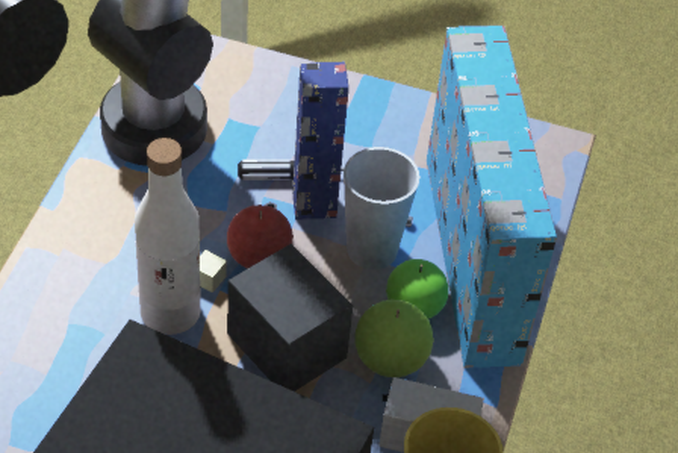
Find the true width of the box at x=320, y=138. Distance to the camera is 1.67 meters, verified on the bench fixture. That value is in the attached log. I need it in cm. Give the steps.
Distance from the camera ≈ 167.0 cm (as stated)
Edges: (295, 139), (342, 142)
Size in pixels = √((342 - 295)² + (142 - 139)²) = 47 px
Focal length ≈ 1490 px
Actual size = distance from the camera × size in pixels / focal length = 167.0 × 47 / 1490 = 5.3 cm
